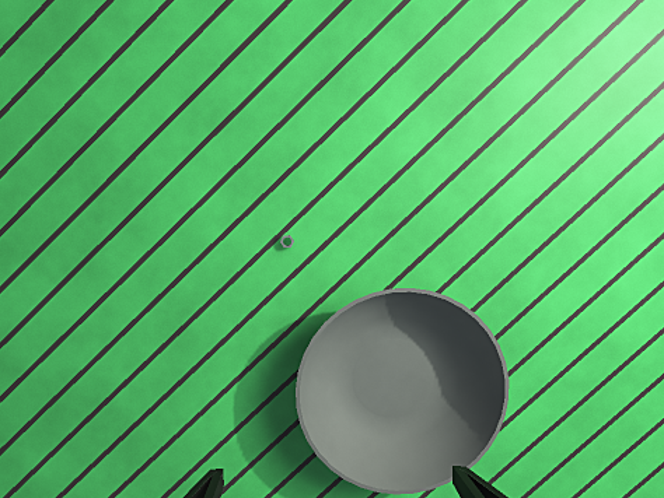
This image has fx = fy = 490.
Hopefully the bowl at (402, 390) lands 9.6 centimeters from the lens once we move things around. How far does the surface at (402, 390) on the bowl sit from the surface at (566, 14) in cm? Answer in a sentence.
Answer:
I'd say 32.5 centimeters.
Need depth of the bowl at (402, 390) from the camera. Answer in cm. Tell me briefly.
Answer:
Maybe 40.9 centimeters.
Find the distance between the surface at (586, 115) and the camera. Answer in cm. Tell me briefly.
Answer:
Roughly 41.1 centimeters.
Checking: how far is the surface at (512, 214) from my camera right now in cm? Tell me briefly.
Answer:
Estimated at 41.1 centimeters.
